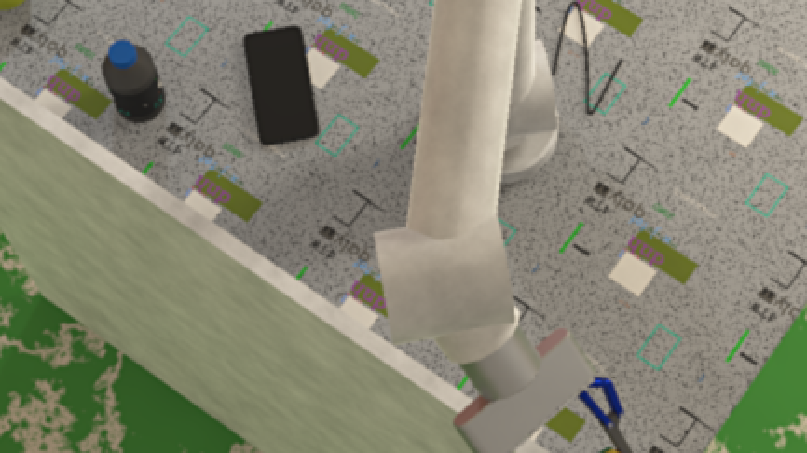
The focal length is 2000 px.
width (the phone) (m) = 0.07
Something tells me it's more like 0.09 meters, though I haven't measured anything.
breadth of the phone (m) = 0.07
